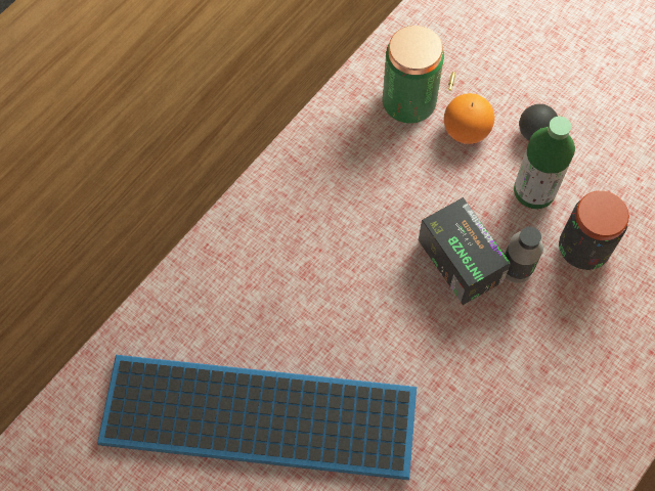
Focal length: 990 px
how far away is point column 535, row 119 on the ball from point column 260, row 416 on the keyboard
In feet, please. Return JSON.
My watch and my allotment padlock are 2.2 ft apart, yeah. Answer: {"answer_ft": 2}
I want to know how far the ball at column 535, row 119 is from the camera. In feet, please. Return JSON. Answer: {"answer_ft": 5}
